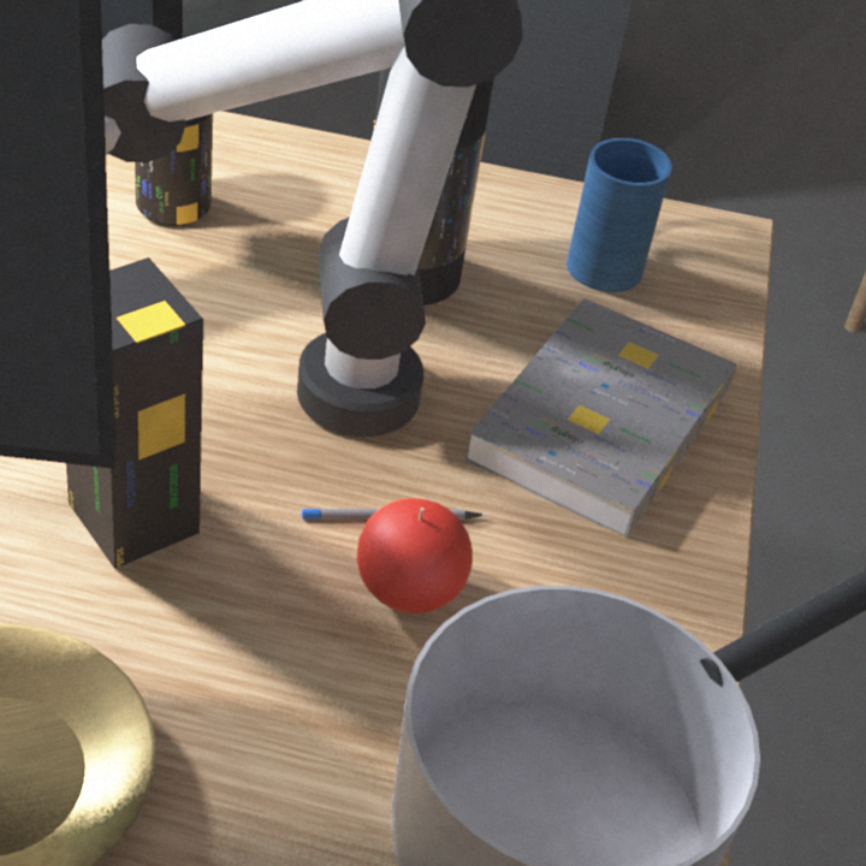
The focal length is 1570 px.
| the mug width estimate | 6.5 cm. |
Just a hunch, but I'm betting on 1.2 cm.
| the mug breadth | 6.5 cm. |
